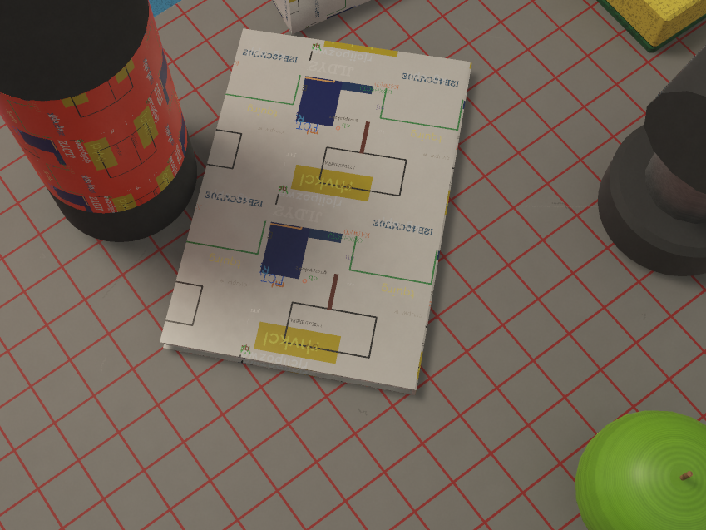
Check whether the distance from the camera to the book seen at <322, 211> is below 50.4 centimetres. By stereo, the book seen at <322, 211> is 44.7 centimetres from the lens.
Yes
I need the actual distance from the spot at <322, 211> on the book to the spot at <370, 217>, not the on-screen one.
2.2 centimetres
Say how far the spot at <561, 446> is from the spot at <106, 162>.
22.3 centimetres
